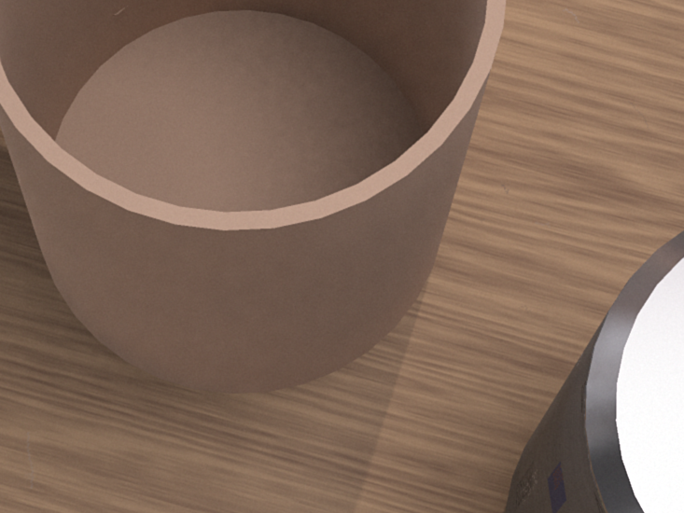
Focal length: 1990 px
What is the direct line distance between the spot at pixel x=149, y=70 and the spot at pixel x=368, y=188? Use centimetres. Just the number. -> 13
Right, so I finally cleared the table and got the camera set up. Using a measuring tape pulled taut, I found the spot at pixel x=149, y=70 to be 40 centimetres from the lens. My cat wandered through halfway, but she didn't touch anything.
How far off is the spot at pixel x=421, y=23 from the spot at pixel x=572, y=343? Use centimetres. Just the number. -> 7
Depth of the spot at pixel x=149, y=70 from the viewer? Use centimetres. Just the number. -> 40
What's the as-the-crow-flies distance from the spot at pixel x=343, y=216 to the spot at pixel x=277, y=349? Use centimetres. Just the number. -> 7
